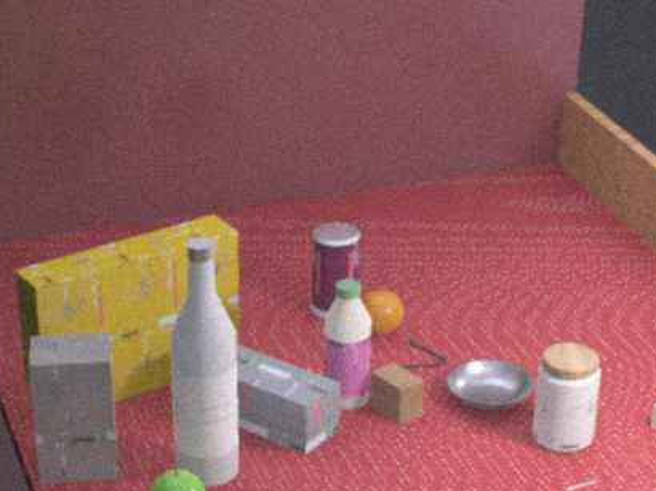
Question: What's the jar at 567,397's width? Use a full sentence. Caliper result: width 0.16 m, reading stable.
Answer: For the jar at 567,397, the width is 0.16 m.

